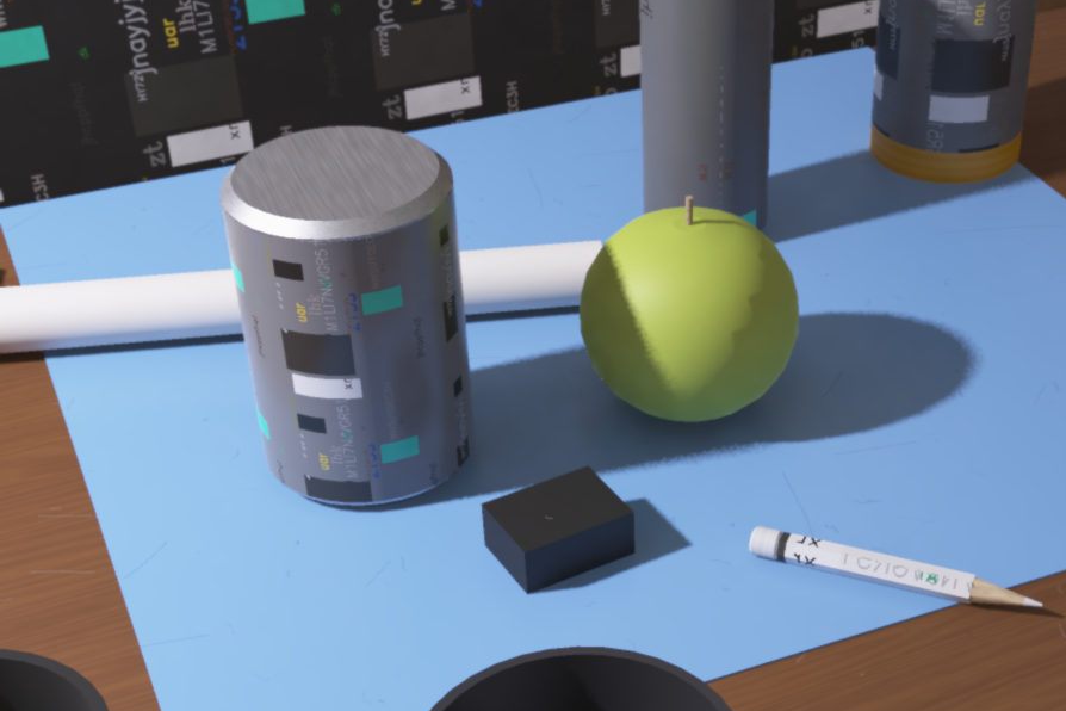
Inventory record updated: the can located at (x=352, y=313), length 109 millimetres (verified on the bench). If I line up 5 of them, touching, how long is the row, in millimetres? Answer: 545
